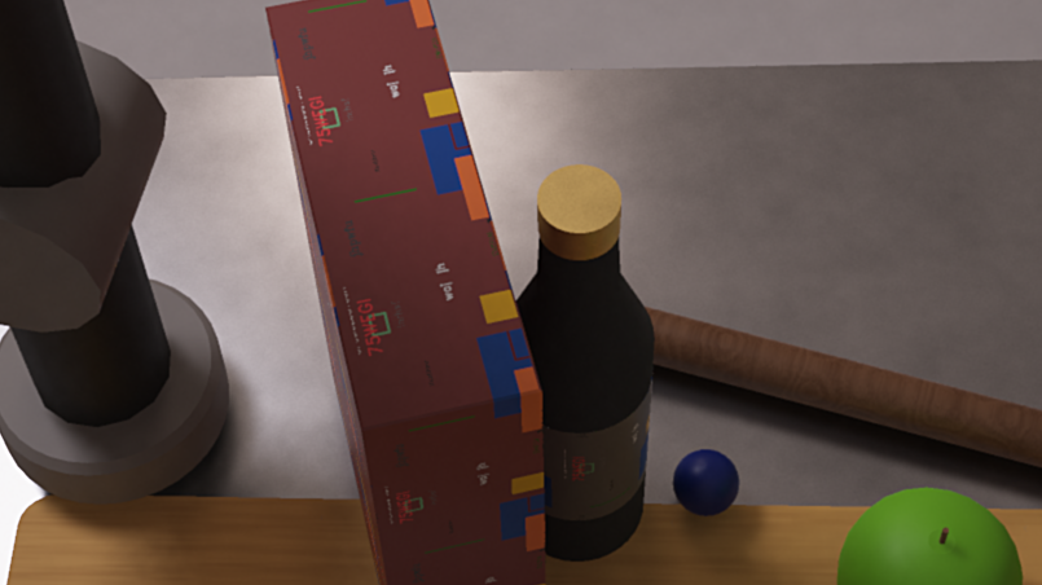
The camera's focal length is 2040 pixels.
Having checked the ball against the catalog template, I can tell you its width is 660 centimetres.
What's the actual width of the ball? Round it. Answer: 660 centimetres can't be right. It looks like about 3 centimetres.
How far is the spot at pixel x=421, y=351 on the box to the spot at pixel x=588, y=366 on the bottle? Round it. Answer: about 14 centimetres
